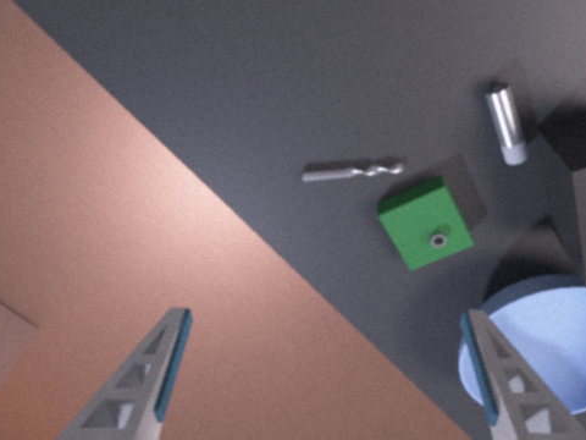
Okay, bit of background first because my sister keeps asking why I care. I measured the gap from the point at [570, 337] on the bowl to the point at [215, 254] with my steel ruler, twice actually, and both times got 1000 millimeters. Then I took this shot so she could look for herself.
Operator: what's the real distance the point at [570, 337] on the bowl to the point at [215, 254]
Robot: 1000 millimeters
